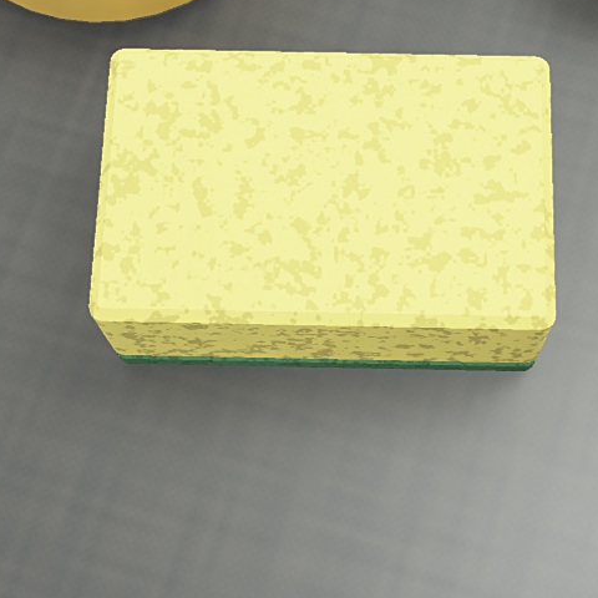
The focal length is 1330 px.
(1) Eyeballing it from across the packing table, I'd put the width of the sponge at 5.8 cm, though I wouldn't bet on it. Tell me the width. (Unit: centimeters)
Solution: 8.8 cm.
